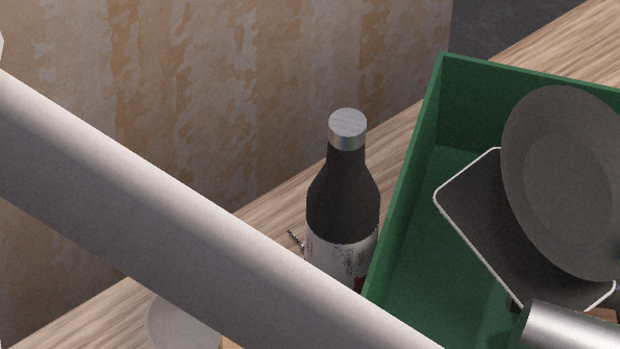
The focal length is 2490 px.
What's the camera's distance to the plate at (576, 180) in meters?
2.06 m
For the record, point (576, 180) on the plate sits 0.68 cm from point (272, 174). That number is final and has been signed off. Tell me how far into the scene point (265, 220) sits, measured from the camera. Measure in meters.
2.17 m
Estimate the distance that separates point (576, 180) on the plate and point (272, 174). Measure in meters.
It looks closer to 0.68 m, so I'd double-check that 0.68 cm.
